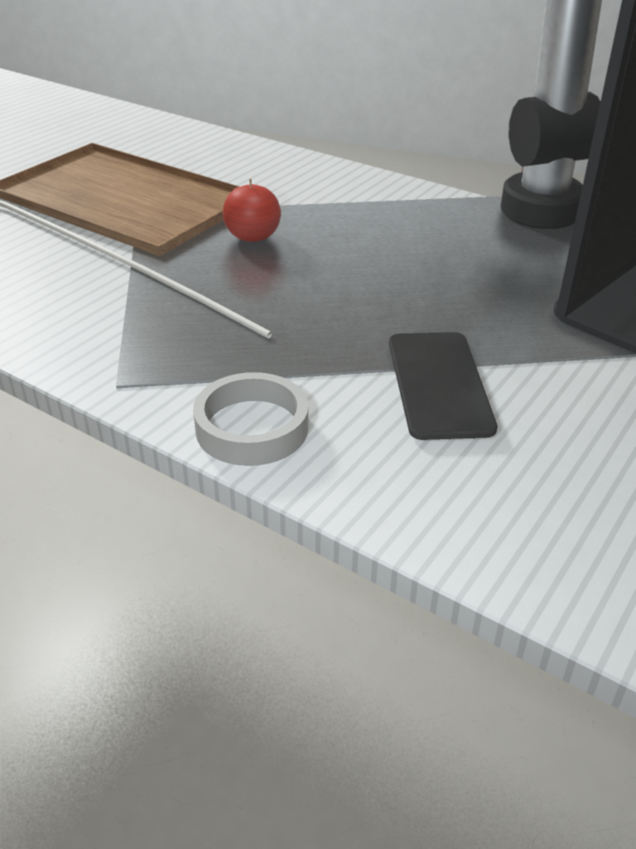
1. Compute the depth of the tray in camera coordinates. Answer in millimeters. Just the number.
1049
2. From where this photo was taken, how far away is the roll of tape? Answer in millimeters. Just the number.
653
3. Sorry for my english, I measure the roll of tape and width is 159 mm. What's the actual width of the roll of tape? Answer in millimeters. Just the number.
159
